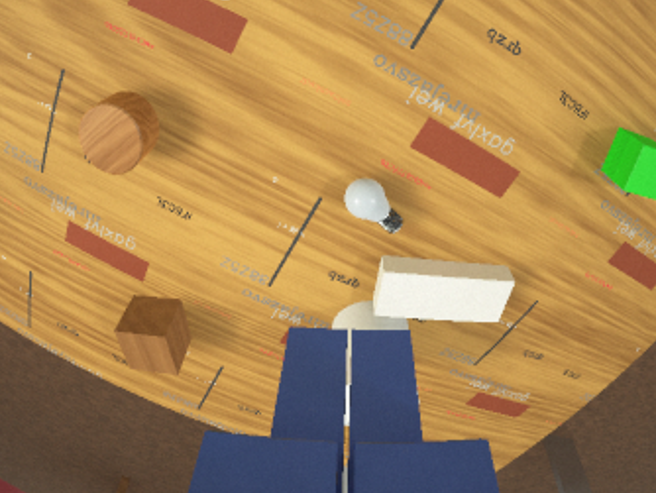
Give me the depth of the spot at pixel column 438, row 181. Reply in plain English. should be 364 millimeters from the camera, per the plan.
In camera coordinates, the spot at pixel column 438, row 181 has a depth of 289 millimeters.

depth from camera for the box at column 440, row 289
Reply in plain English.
The z-distance from the camera to the box at column 440, row 289 is 314 millimeters.

